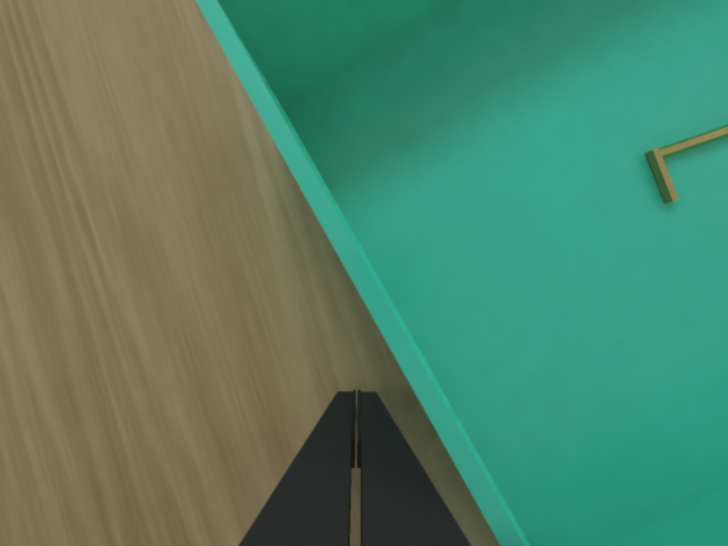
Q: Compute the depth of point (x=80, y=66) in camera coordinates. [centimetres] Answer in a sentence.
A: The z-distance from the camera to point (x=80, y=66) is 13.3 cm.
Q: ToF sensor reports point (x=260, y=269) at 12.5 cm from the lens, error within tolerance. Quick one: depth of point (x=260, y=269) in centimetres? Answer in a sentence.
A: The depth of point (x=260, y=269) is 12.5 cm.
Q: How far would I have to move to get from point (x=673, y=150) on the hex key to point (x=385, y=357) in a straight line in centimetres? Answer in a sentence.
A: The distance from point (x=673, y=150) on the hex key to point (x=385, y=357) is 12.1 cm.
